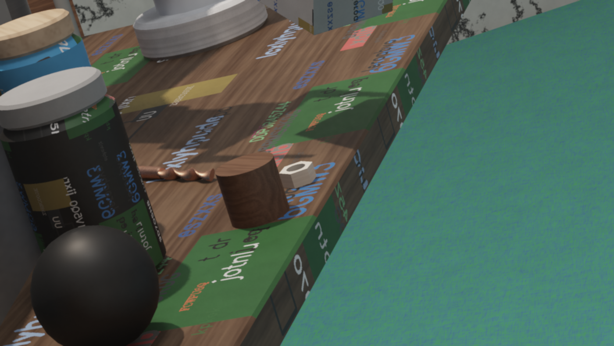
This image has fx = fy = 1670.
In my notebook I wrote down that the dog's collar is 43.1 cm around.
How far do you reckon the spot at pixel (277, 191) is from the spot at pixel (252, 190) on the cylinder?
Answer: 1.8 cm
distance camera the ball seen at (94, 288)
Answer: 83.3 cm
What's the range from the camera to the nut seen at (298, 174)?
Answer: 104 cm
